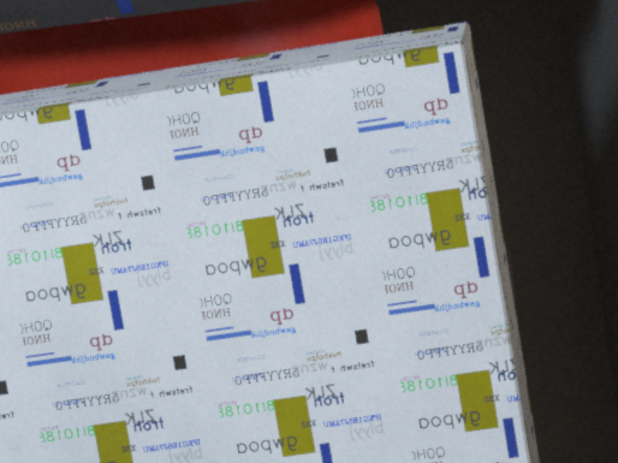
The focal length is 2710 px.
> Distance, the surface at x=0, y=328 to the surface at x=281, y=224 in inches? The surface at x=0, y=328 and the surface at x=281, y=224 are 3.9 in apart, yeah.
3.9 in
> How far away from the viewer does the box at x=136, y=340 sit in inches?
34.7 in
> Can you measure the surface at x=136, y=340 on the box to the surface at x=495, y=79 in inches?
12.8 in
